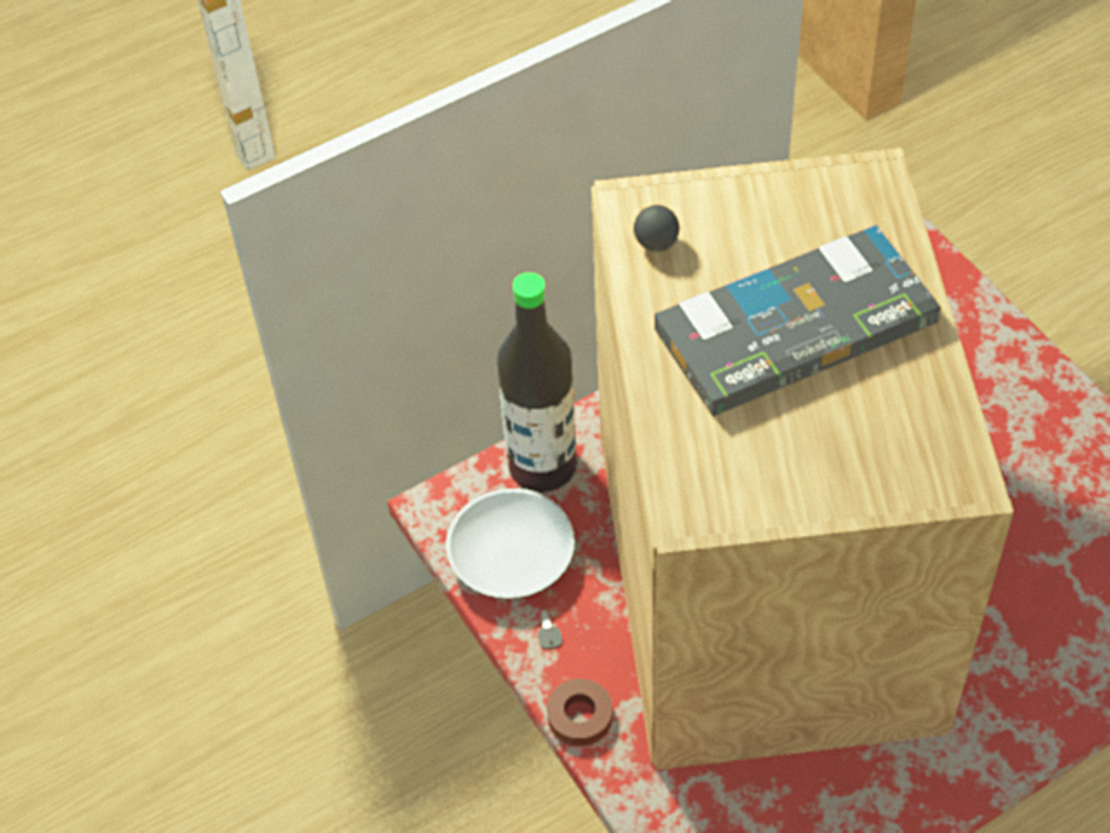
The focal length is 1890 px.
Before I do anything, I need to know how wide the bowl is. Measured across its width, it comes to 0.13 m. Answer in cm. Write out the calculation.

Actual size = 13.0 cm (from the question)
Answer: 13.0 cm
